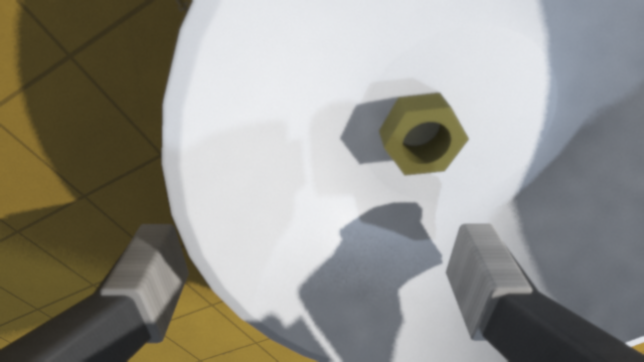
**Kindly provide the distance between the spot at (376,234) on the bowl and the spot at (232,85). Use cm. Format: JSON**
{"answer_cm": 7.2}

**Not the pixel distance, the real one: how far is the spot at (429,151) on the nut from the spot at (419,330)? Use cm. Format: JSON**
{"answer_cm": 5.8}

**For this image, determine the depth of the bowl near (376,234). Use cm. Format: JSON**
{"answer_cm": 11.8}

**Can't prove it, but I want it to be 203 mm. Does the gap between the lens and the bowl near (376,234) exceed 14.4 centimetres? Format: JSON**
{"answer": false}

